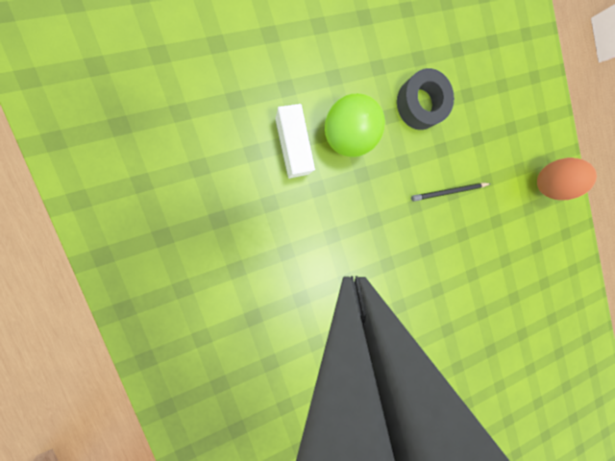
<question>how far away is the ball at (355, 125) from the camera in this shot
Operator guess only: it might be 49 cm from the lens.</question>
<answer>Close to 22.2 cm.</answer>
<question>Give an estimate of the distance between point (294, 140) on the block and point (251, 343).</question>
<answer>Around 20.6 cm, point to point.</answer>
